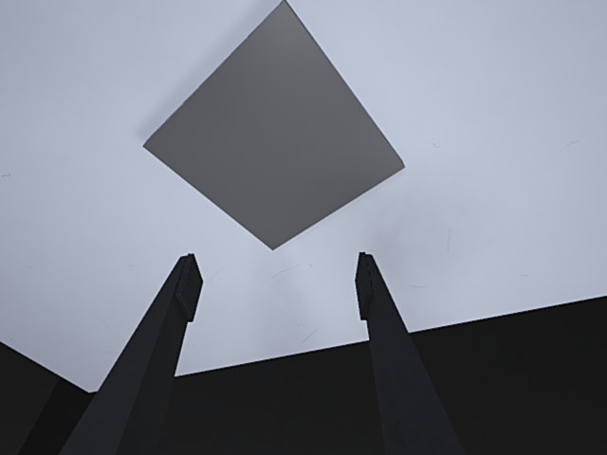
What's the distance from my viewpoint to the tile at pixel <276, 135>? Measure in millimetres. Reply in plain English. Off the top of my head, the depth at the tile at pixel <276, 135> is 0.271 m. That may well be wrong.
174 mm, roughly.
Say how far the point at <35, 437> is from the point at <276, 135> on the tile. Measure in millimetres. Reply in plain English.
My estimate is 1503 mm.
